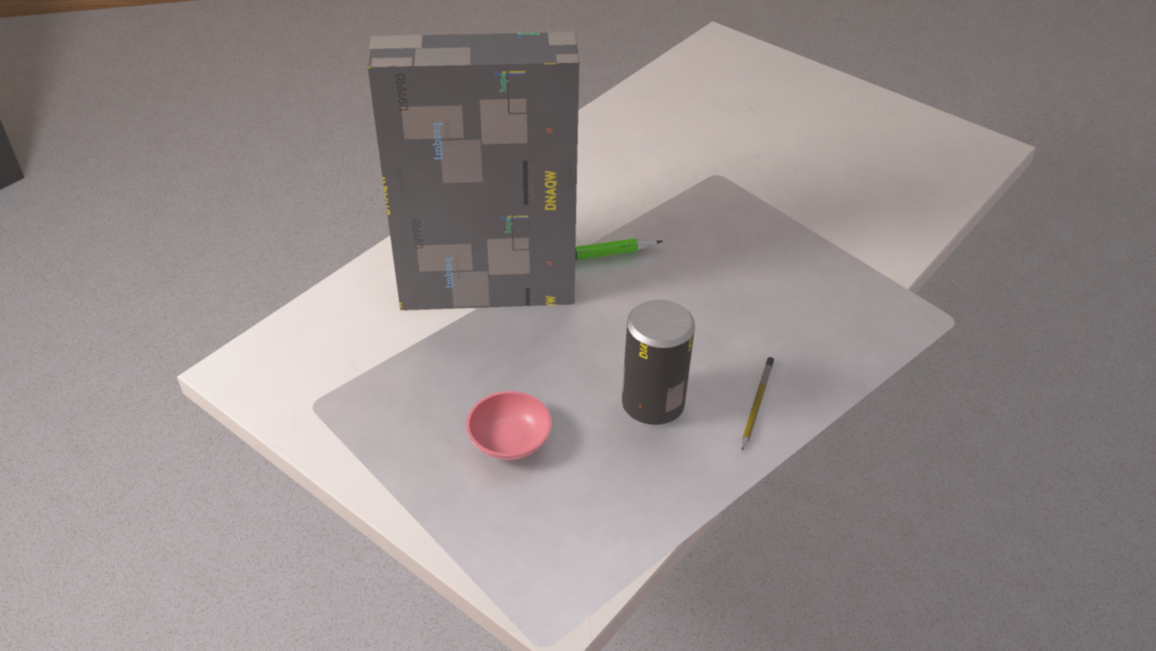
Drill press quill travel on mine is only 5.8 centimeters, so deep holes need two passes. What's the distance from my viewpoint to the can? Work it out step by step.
Real size: about 6.3 cm
Opposite edges: (624, 360), (689, 365)
Apparent size = sqrt((689 - 624)^2 + (365 - 360)^2) = 65 px
Focal length: about 1080 px
Distance from the camera = focal length * real size / apparent size = 1080 * 6.3 / 65 = 104.7 cm
